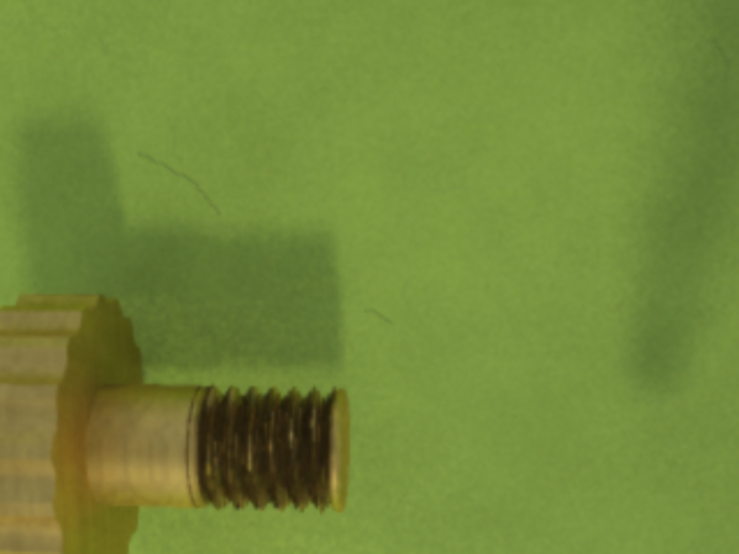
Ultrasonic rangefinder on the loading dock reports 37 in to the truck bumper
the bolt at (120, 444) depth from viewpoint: 4.6 in
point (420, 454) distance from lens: 5.6 in
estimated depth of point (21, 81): 5.5 in
